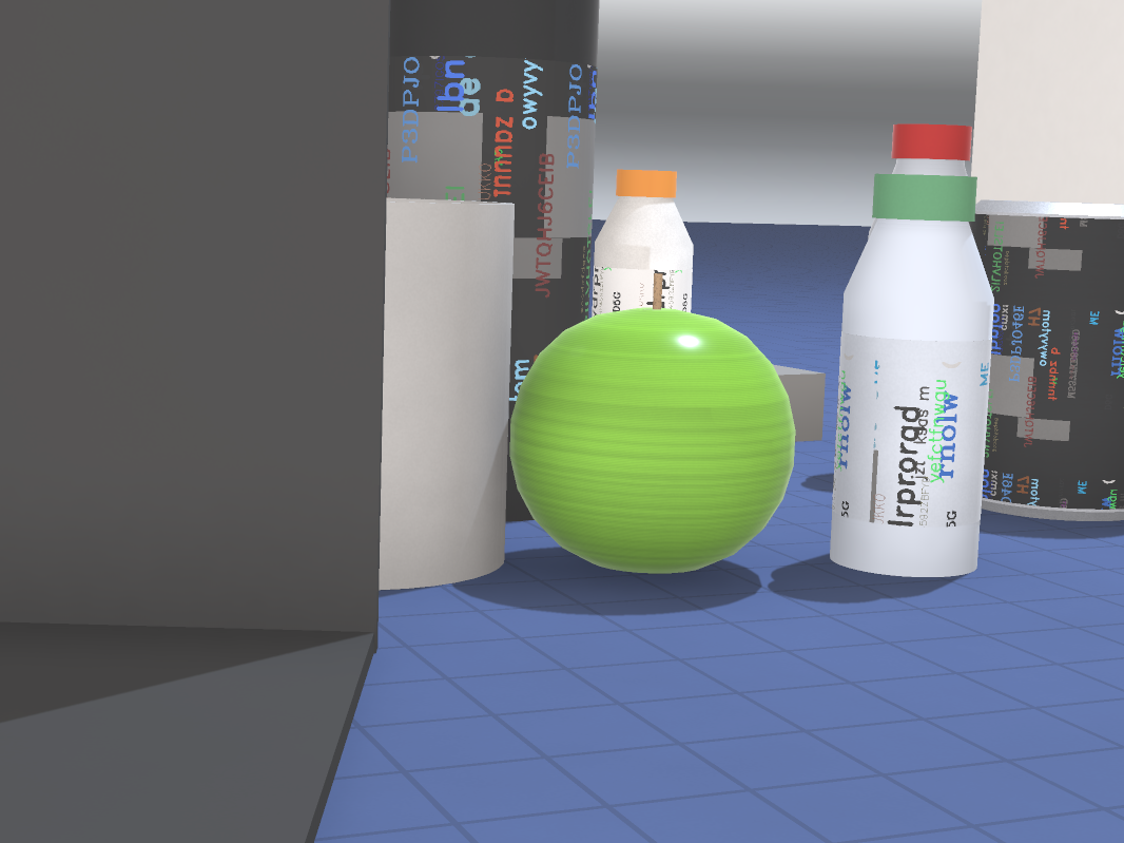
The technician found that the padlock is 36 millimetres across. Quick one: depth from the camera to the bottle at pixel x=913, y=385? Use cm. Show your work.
Physical size: about 4.3 cm
Edge pixels: (840, 371), (988, 379)
Apparent size = sqrt((988 - 840)^2 + (379 - 371)^2) = 148 px
Focal length: about 1800 px
Distance = focal length * physical size / apparent size = 1800 * 4.3 / 148 = 52.3 cm
